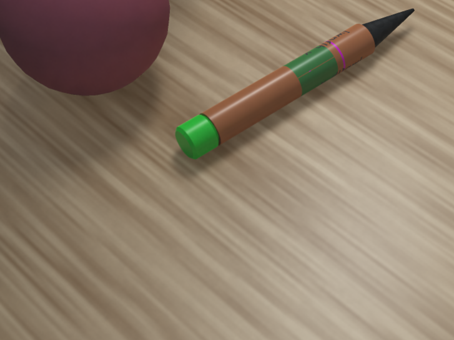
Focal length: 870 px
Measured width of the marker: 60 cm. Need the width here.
It looks closer to 1.2 cm, so I'd double-check that 60 cm.
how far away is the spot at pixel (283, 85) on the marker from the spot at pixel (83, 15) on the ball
6.8 cm.
